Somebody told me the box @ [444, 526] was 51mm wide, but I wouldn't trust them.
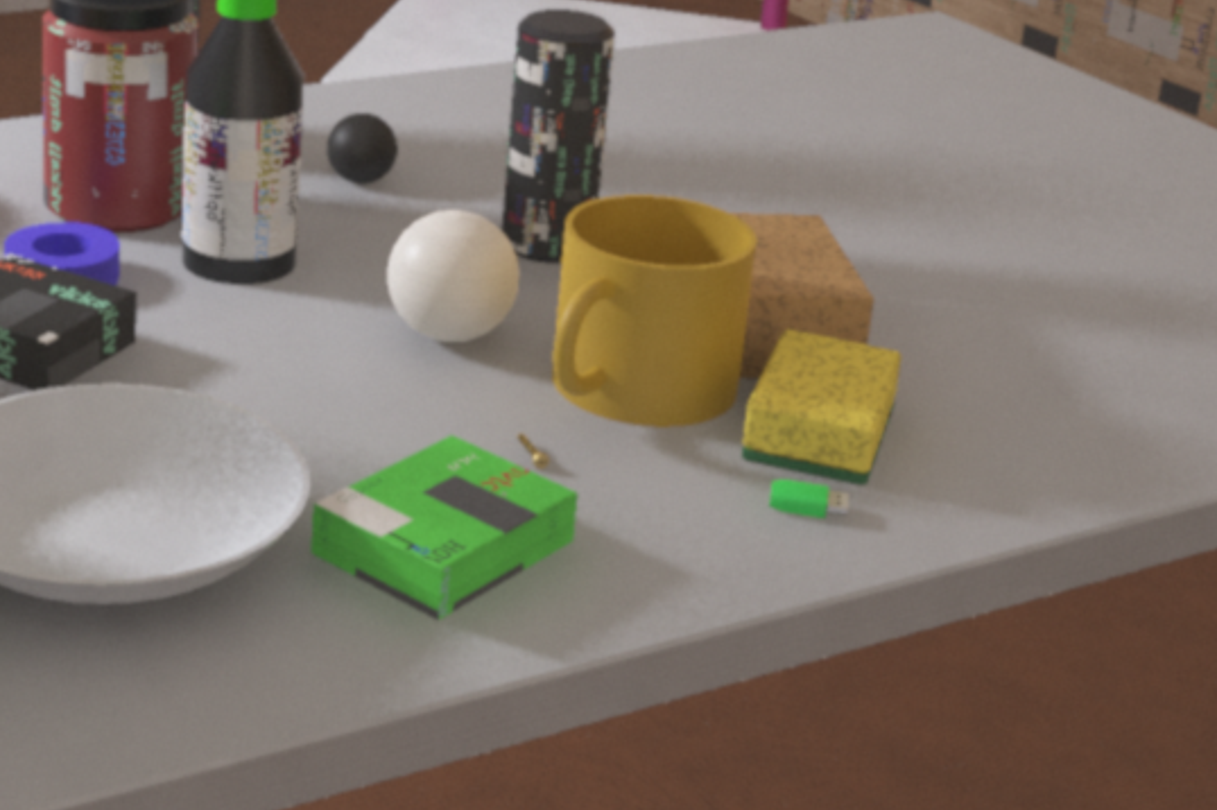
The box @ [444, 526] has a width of 96mm.
